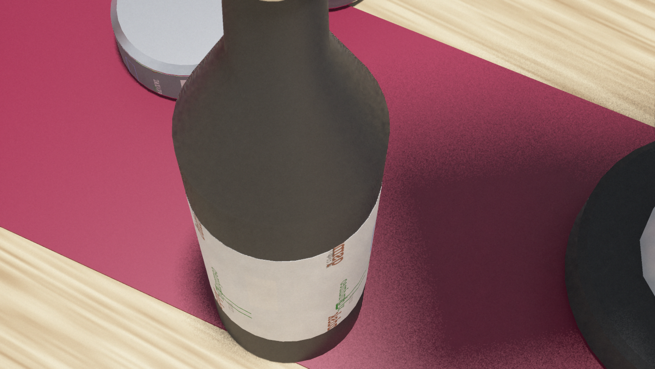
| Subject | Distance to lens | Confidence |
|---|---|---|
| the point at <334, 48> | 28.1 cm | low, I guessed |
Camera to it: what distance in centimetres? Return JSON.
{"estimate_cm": 31.9}
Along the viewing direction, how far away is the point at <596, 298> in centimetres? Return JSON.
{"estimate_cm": 49.7}
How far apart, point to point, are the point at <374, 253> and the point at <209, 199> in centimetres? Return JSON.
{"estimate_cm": 20.5}
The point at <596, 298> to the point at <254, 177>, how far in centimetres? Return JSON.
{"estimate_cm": 23.1}
